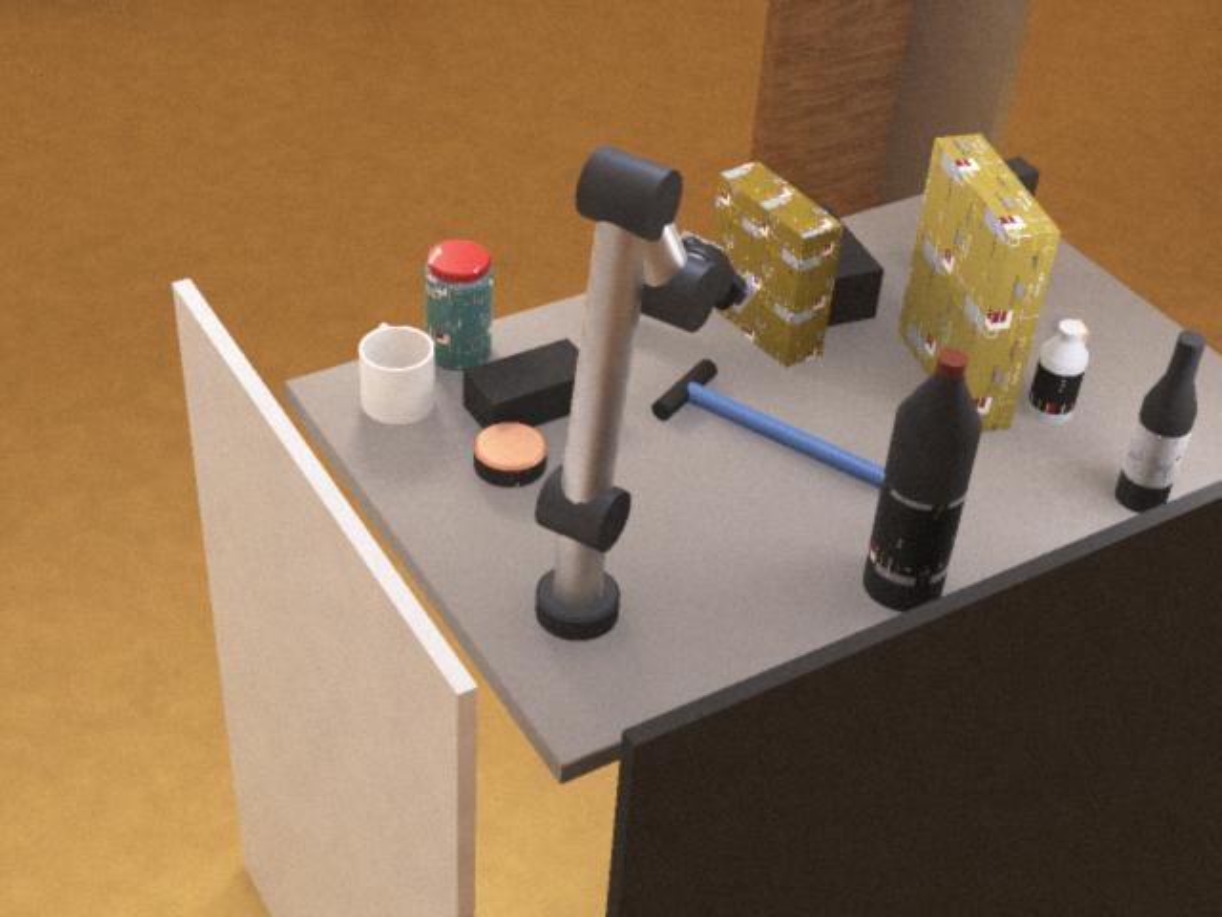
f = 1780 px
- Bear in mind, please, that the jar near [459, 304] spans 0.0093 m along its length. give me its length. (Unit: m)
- That 0.0093 m doesn't fit this picture. I'd estimate 0.16 m.
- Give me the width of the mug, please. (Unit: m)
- approx. 0.08 m
